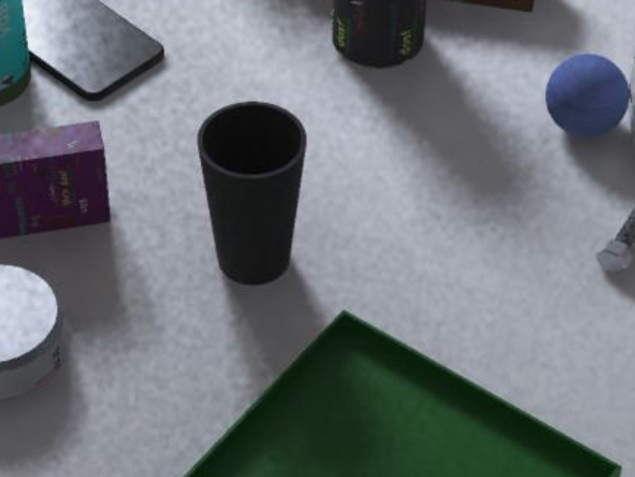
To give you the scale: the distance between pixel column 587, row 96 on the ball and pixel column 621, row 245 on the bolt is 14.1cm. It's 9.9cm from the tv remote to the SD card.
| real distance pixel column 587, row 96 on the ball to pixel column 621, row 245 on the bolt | 14.1cm |
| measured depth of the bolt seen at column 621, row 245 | 155.5cm |
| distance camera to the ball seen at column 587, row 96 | 162cm |
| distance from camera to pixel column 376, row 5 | 166.7cm |
